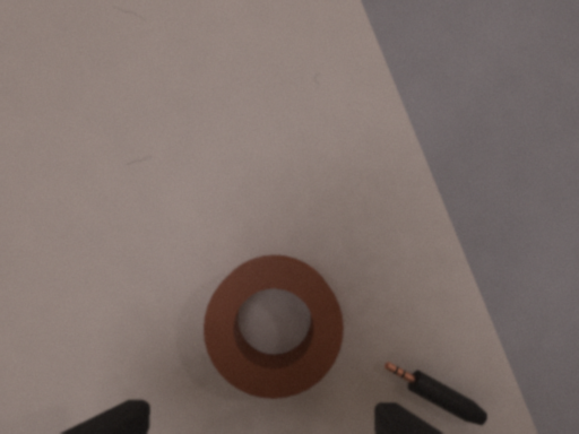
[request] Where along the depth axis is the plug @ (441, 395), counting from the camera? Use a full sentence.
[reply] The distance between the lens and the plug @ (441, 395) is 18.7 centimeters.
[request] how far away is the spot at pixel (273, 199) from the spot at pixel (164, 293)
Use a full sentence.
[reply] The segment joining the spot at pixel (164, 293) and the spot at pixel (273, 199) has a length of 6.3 centimeters.
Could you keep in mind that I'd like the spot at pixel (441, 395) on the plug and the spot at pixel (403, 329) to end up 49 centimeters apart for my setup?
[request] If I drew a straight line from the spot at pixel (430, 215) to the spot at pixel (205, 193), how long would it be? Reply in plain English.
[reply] Straight-line distance, the spot at pixel (430, 215) to the spot at pixel (205, 193): 10 centimeters.
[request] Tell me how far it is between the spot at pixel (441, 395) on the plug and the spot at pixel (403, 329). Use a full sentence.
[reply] In the real scene, the spot at pixel (441, 395) on the plug and the spot at pixel (403, 329) are separated by 3 centimeters, point to point.
